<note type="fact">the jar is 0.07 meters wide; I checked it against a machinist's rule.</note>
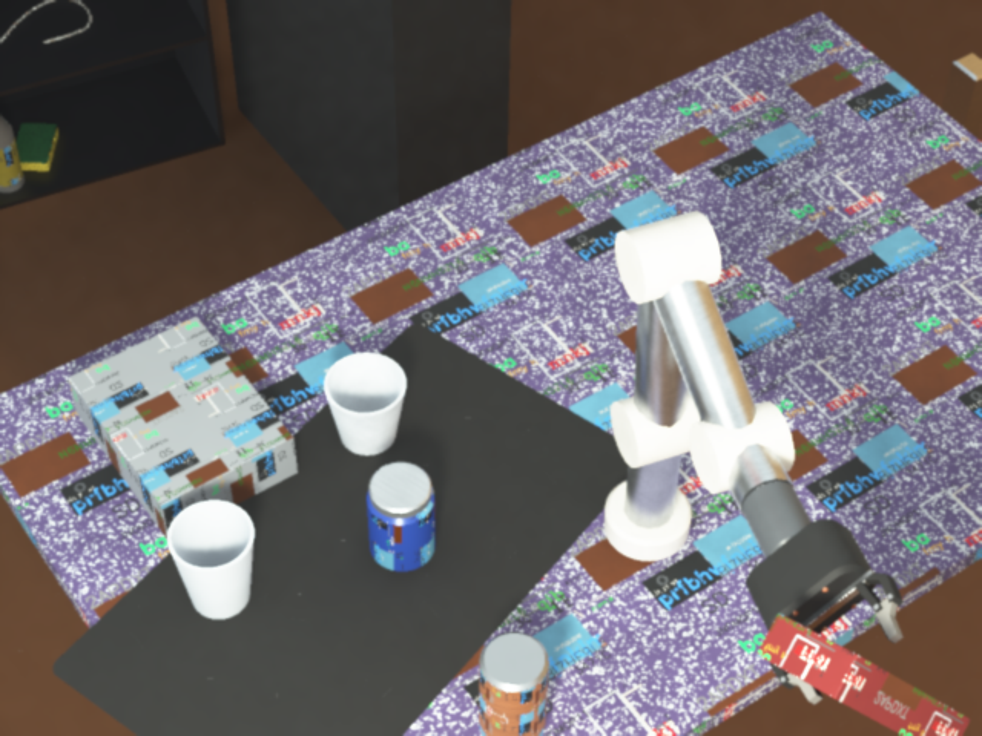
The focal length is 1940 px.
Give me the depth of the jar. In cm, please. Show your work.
Real size = 7.0 cm (as stated)
Edges: (369, 518), (433, 515)
Apparent size = √((433 − 369)² + (518 − 515)²) = 64 px
Distance from the camera = focal length × real size ÷ apparent size = 1940 × 7.0 ÷ 64 = 212.2 cm
